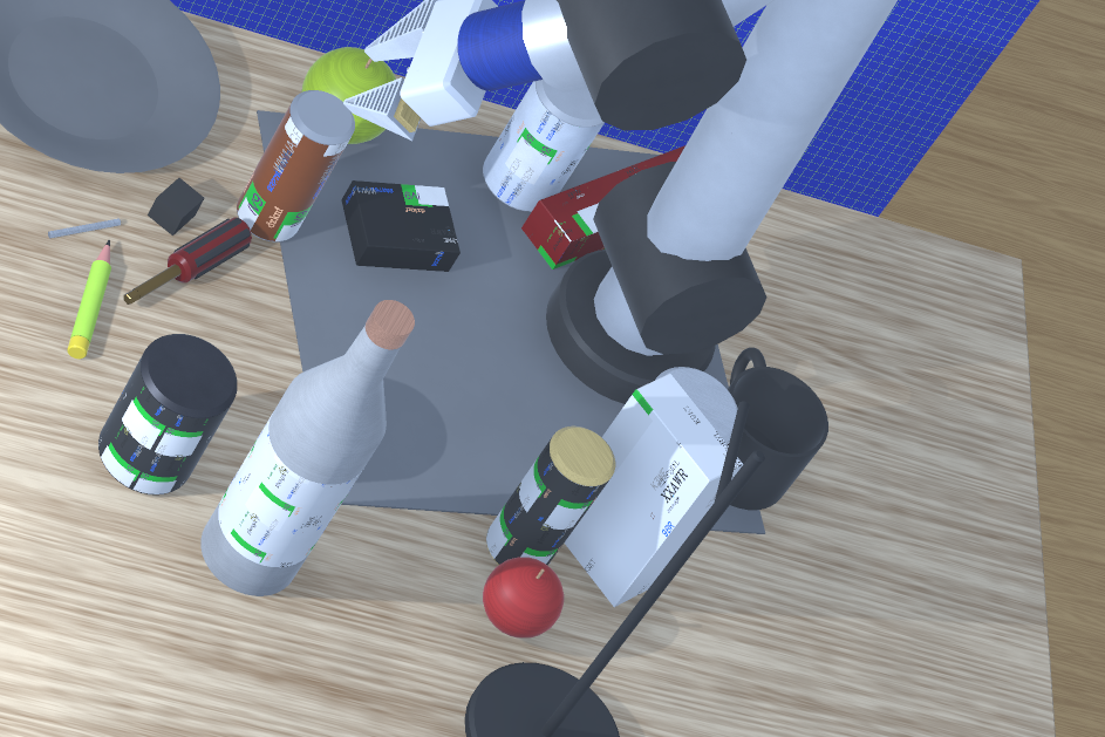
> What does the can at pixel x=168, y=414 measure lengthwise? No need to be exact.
13 centimeters
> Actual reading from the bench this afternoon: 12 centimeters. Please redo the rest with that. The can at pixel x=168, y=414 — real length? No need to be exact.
12 centimeters
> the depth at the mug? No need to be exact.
301 centimeters
